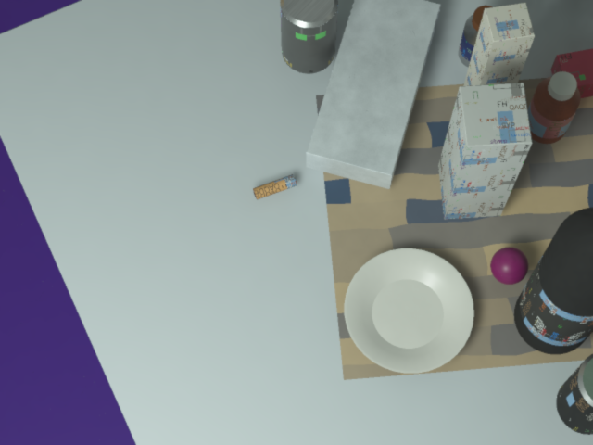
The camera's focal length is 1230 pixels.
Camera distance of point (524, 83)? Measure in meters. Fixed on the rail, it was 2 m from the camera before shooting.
2 m
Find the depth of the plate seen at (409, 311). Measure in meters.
about 1.86 m
